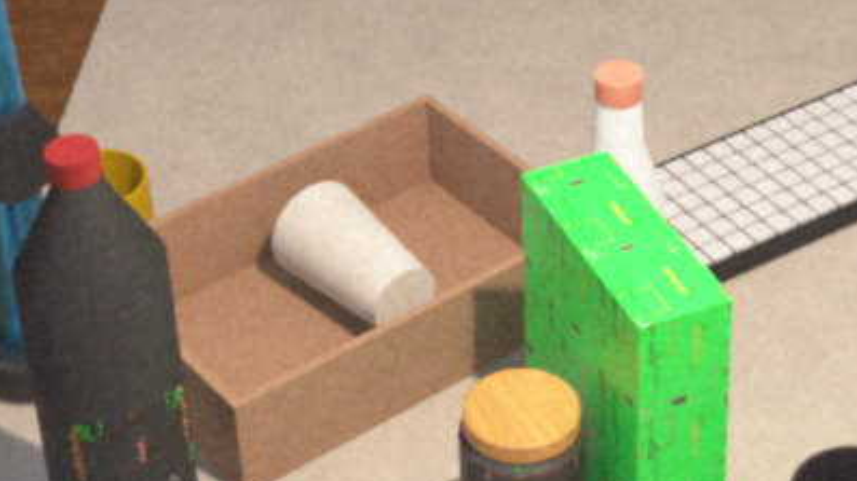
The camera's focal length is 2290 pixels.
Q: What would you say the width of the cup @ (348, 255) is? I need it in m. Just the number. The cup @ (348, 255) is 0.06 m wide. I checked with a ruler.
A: 0.06
